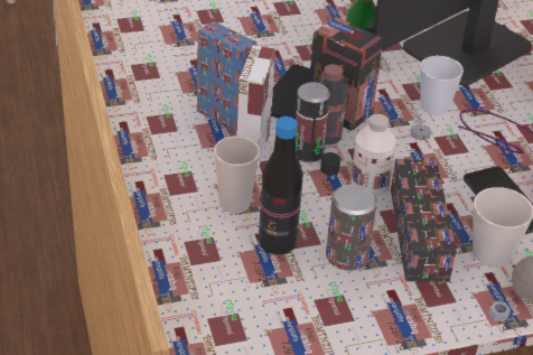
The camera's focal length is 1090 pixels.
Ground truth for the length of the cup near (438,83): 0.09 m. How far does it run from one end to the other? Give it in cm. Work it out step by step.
Physical size = 9.0 cm (as stated)
There's nothing to calculate: the length is 9.0 cm.
